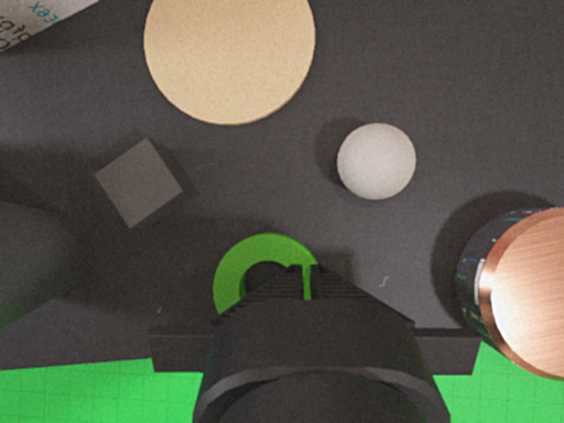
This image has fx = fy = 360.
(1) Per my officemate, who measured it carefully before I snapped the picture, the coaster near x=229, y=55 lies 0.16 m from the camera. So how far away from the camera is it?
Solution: 0.16 m
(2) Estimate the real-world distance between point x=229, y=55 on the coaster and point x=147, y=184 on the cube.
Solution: 0.07 m
